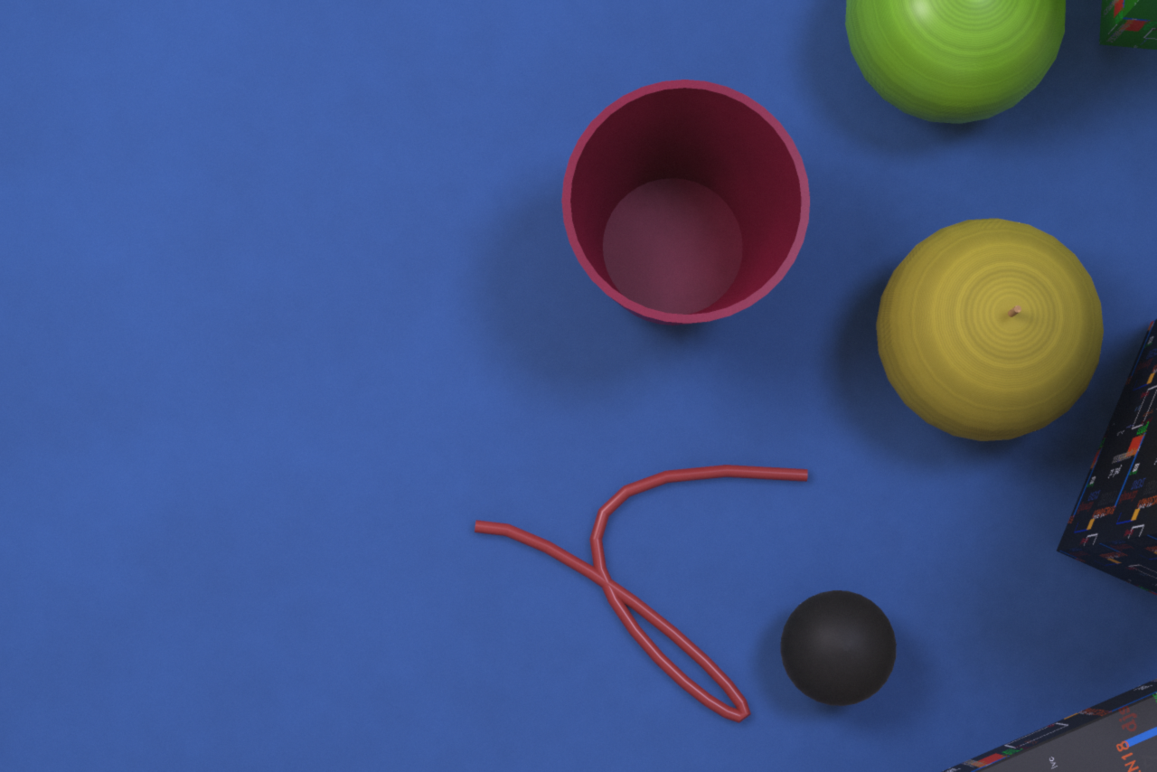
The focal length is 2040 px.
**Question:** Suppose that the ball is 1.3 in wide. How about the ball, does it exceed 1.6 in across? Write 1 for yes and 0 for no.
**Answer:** 0

